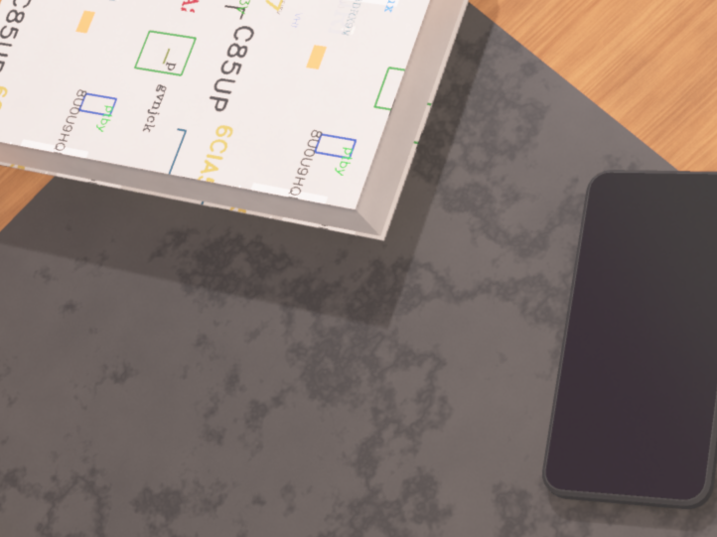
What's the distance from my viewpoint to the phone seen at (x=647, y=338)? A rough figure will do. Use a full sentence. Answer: The z-distance from the camera to the phone seen at (x=647, y=338) is 86 cm.
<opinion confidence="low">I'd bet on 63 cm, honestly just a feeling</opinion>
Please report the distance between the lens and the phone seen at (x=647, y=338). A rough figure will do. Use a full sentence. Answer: Along the camera's viewing axis, the phone seen at (x=647, y=338) is 86 cm out.
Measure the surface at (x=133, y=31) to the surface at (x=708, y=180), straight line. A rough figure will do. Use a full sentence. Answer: The direct distance between the surface at (x=133, y=31) and the surface at (x=708, y=180) works out to 29 cm.
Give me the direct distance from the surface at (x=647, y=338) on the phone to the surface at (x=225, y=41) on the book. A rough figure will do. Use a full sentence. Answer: A string stretched from the surface at (x=647, y=338) on the phone to the surface at (x=225, y=41) on the book would measure 25 cm.
